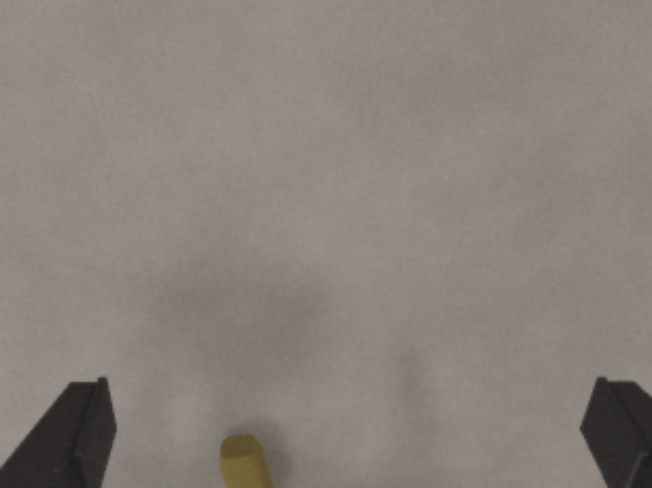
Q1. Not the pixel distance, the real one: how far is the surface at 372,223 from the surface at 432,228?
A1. 19 millimeters

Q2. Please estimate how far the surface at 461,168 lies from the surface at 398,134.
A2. 23 millimeters

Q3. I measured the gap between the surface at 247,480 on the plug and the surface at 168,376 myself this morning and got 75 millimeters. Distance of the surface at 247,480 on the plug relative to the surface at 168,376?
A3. 75 millimeters

